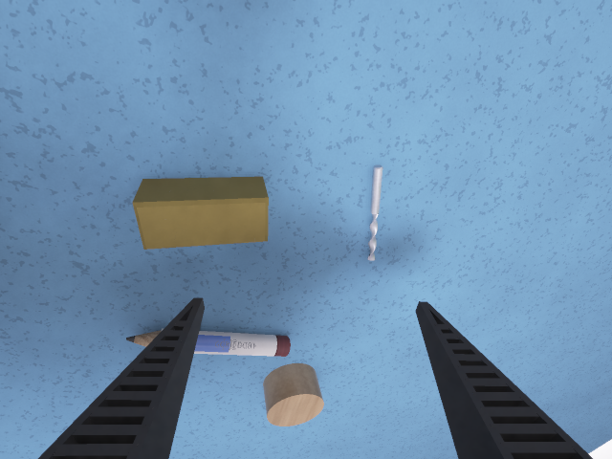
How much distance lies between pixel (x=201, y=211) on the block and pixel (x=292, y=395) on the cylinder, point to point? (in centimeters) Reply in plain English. approx 15.1 centimetres
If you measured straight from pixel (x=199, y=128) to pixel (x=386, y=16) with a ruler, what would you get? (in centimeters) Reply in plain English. Estimated: 8.5 centimetres.
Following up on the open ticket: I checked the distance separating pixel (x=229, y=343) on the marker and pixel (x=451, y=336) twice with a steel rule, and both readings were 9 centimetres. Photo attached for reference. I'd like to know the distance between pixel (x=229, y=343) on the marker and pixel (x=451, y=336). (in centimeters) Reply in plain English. I get 9 centimetres.
